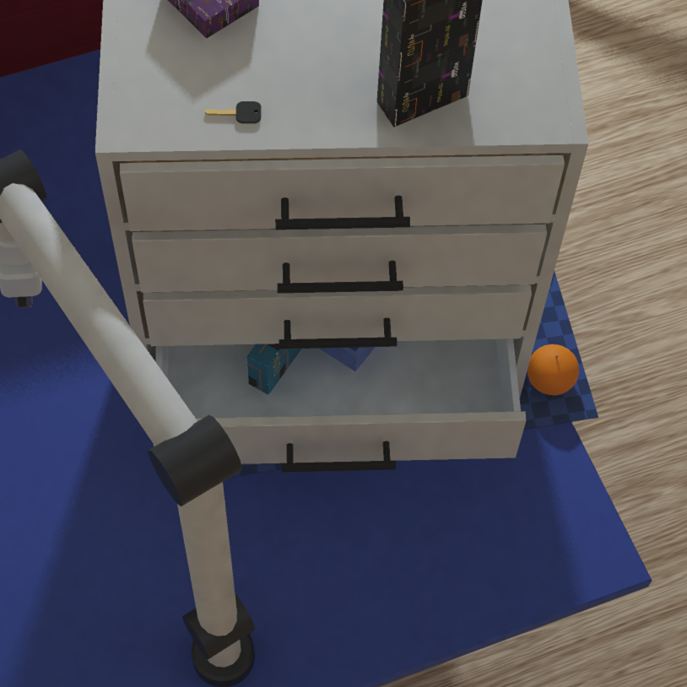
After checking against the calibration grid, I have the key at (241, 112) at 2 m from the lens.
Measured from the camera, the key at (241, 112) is 2 m away.
